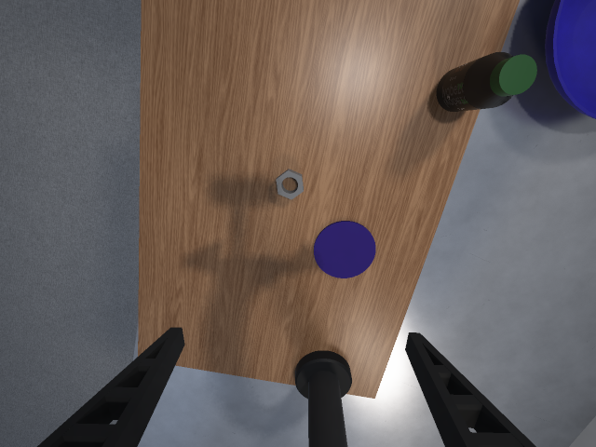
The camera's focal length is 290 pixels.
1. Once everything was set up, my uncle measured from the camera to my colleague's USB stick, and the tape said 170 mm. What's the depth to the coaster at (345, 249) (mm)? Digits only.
395
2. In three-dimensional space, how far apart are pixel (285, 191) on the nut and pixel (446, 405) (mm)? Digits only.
294
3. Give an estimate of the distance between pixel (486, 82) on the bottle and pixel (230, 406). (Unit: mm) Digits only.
581
